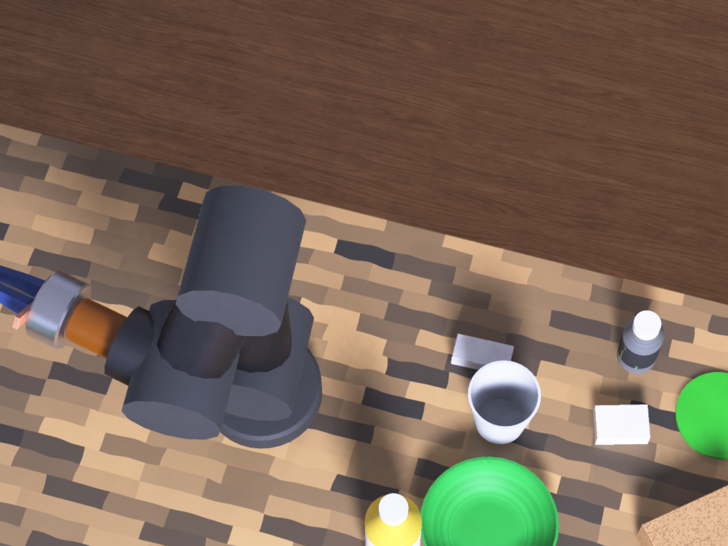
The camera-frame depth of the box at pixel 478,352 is 2.1 m.
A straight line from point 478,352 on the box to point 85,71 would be 1.2 m long.
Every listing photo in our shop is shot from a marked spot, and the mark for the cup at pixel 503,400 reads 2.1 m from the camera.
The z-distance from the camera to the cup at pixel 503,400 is 2.1 m.
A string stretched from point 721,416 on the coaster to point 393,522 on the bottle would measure 0.4 m.
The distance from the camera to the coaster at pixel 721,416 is 2.1 m.
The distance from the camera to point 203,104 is 3 m.
